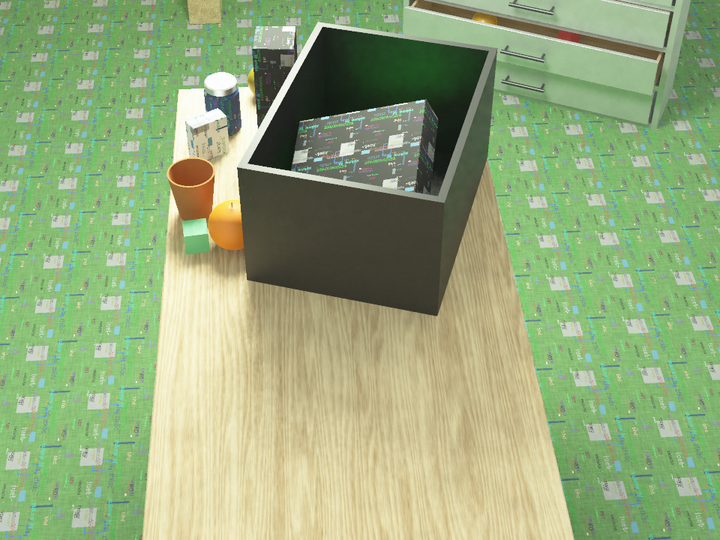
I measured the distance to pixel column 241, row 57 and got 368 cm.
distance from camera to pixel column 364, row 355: 175 cm.
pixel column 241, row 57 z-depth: 368 cm.
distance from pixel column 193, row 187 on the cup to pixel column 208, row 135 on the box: 18 cm.
